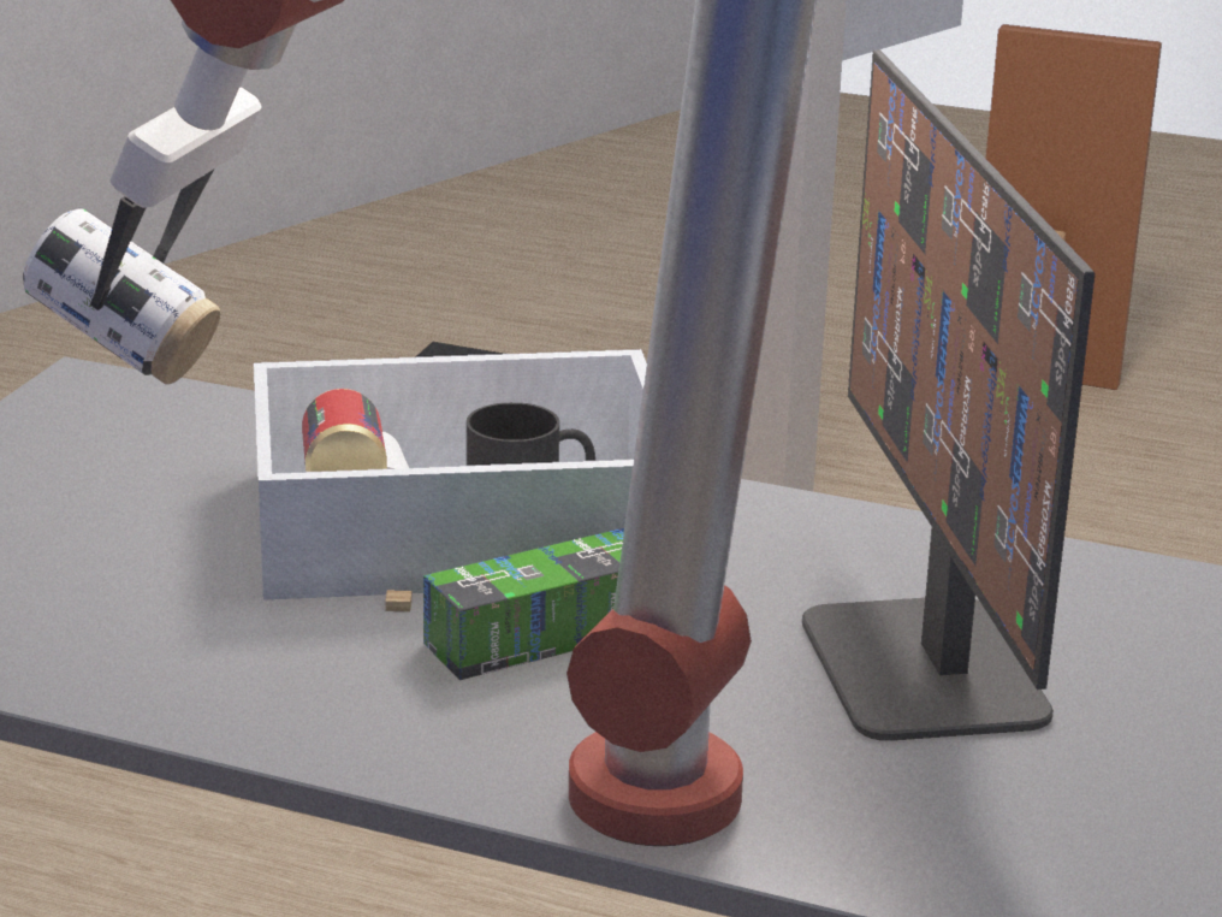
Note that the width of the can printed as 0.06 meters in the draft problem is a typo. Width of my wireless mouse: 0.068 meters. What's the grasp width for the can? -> 0.07 meters
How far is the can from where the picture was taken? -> 2.27 meters
